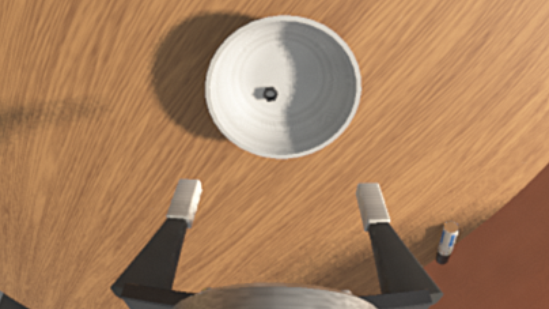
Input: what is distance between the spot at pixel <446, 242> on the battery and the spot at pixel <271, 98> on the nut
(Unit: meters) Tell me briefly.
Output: roughly 0.268 meters
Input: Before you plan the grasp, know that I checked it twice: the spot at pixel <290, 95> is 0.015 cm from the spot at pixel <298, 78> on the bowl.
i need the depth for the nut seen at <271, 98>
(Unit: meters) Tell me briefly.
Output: About 0.226 meters from the camera.
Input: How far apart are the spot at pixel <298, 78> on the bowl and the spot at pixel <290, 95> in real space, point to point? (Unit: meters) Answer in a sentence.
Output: It looks closer to 0.015 meters, so I'd double-check that 0.015 cm.
